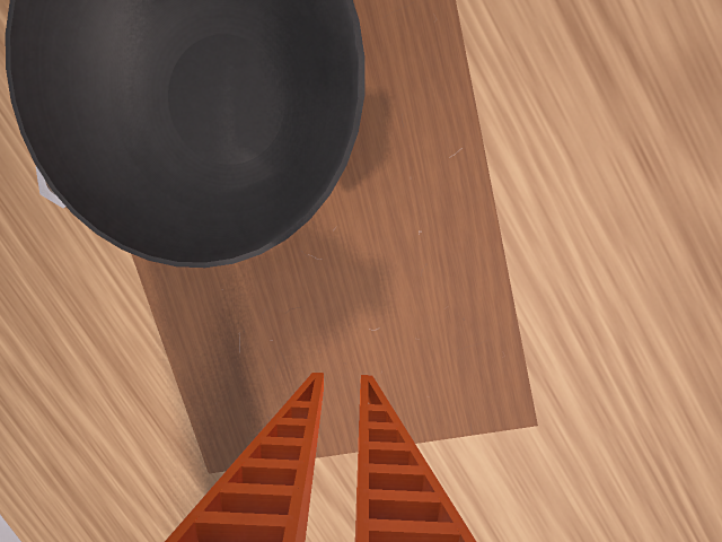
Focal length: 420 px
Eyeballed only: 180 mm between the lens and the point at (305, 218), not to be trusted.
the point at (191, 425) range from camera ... 332 mm.
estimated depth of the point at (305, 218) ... 223 mm.
